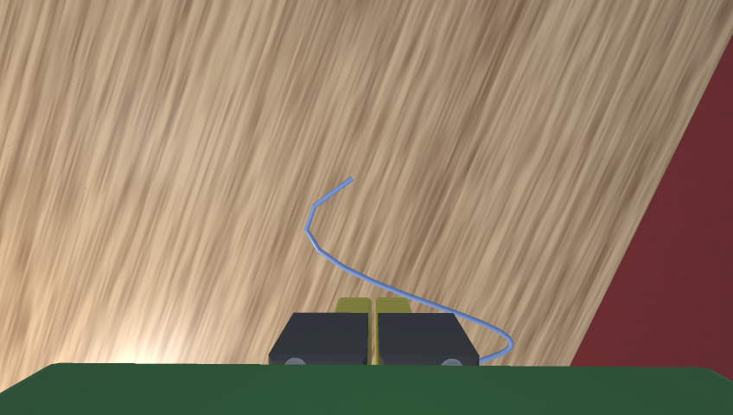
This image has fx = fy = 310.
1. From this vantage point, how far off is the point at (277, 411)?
50 millimeters from the camera.
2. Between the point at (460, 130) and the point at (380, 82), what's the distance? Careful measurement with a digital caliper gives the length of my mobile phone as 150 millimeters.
Roughly 70 millimeters in a straight line.
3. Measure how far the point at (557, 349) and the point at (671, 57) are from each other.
It's about 237 millimeters.
